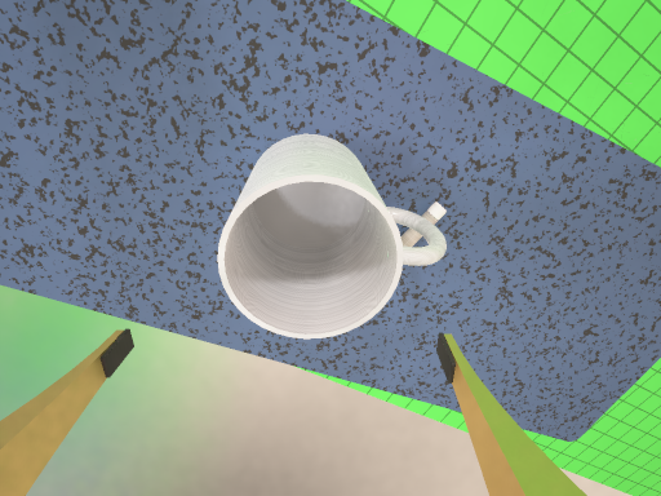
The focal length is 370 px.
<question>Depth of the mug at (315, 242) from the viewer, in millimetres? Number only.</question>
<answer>282</answer>
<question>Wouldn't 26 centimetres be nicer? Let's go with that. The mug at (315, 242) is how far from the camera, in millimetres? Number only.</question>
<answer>282</answer>
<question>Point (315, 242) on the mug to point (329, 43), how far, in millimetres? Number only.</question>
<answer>133</answer>
